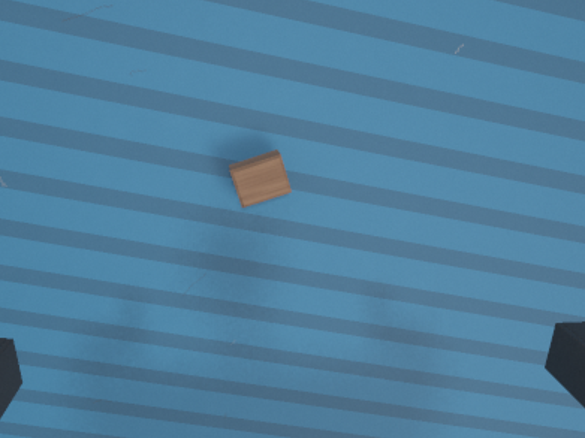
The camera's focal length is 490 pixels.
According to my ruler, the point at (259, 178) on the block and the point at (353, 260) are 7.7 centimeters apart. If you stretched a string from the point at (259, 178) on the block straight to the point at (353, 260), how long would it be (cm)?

I get 7.7 centimeters.

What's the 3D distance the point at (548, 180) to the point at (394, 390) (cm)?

Straight line: 14.9 centimeters.

